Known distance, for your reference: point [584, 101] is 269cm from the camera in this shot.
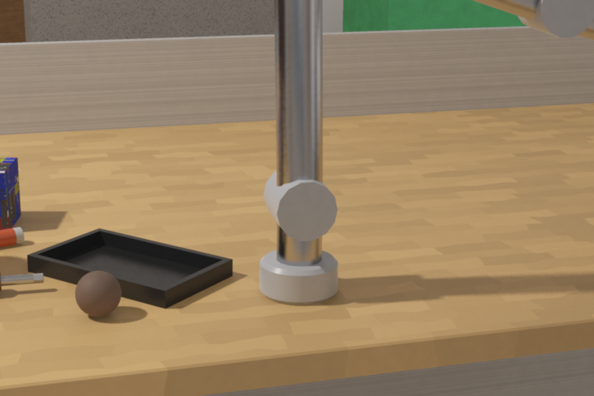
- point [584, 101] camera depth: 269cm
